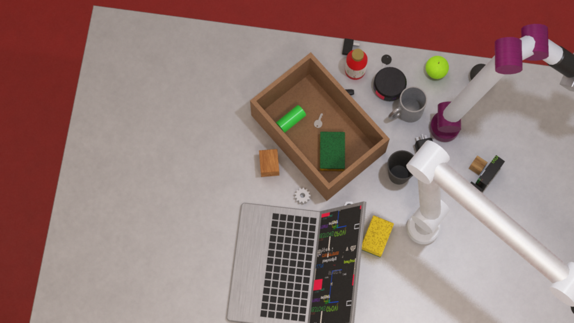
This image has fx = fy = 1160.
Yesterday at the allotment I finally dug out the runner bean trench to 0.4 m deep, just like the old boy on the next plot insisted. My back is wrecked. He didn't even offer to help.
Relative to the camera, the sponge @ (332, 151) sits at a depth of 3 m.
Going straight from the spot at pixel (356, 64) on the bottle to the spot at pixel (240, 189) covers 0.4 m.
